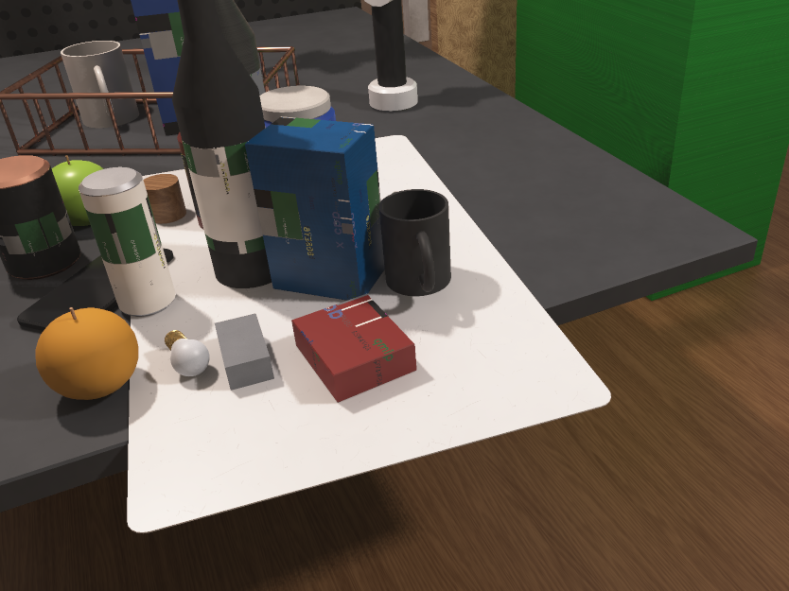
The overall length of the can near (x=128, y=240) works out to 13.9 cm.
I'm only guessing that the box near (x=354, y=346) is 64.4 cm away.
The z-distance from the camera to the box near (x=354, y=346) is 61 cm.
